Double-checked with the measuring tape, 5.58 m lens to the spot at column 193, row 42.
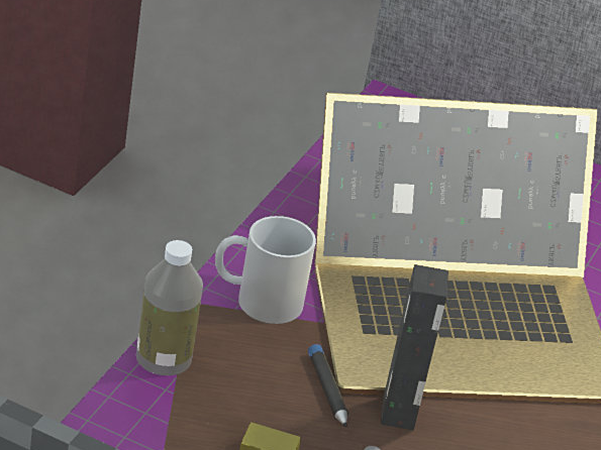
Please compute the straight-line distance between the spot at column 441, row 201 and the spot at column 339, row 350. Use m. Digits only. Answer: 0.36
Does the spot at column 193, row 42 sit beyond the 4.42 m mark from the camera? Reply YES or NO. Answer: YES
